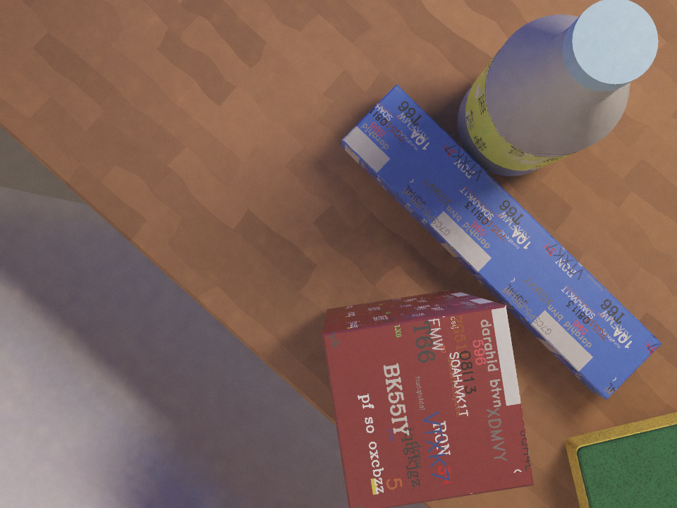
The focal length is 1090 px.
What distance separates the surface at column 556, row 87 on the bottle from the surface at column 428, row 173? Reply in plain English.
Straight-line distance, the surface at column 556, row 87 on the bottle to the surface at column 428, row 173: 15.9cm.
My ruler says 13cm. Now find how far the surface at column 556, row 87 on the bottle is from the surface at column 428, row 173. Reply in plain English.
Straight-line distance, the surface at column 556, row 87 on the bottle to the surface at column 428, row 173: 13cm.
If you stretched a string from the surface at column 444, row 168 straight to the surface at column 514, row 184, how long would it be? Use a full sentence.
The vector from the surface at column 444, row 168 to the surface at column 514, row 184 has a length of 4.5cm.
